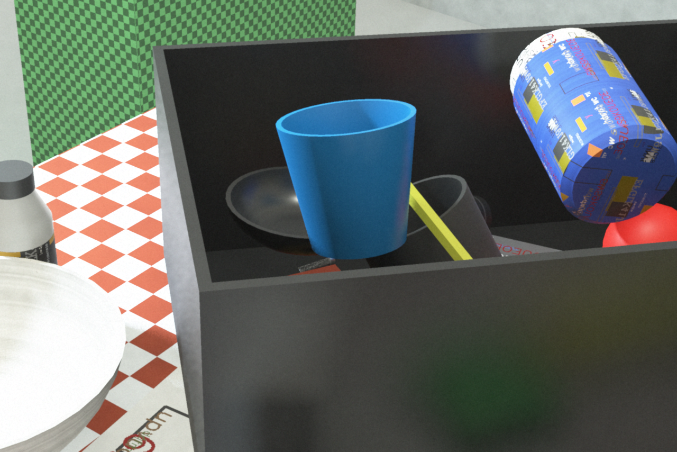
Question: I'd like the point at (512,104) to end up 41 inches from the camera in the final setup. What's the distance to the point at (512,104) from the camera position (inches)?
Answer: 34.7

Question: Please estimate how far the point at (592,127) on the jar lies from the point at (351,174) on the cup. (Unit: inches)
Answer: 7.3

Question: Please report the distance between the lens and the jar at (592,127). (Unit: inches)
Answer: 28.9

